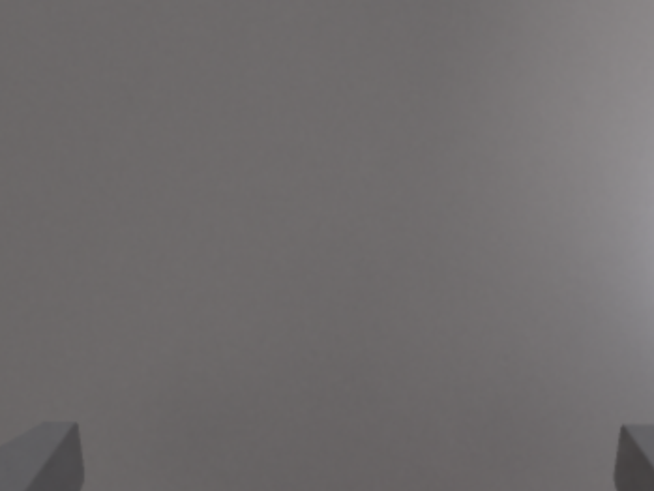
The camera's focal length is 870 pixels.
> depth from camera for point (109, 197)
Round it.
37 centimeters.
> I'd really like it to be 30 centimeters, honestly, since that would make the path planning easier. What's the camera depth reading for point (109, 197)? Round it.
37 centimeters.
